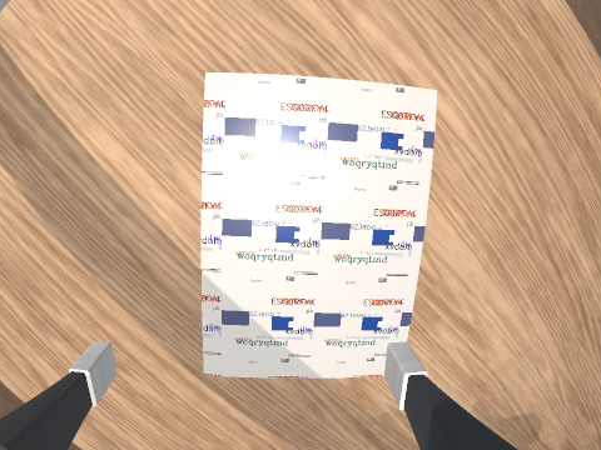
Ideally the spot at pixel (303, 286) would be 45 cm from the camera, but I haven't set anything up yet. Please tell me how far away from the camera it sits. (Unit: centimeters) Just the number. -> 38.7
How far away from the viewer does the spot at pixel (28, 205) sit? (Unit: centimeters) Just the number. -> 34.2
